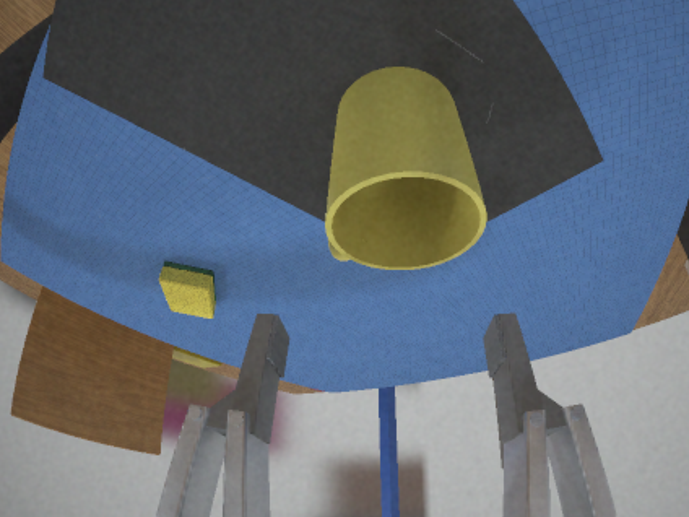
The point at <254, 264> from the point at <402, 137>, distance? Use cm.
The distance from the point at <254, 264> to the point at <402, 137> is 27cm.
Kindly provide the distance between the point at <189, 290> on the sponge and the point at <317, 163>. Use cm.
Taking depth into account, the point at <189, 290> on the sponge and the point at <317, 163> are 24cm apart.
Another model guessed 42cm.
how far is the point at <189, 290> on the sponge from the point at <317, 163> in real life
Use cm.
Measured point to point, the point at <189, 290> on the sponge and the point at <317, 163> are 24cm apart.
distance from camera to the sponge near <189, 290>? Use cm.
The depth of the sponge near <189, 290> is 38cm.
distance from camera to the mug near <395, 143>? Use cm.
The camera is separated from the mug near <395, 143> by 14cm.
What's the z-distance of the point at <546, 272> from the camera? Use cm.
The depth of the point at <546, 272> is 37cm.
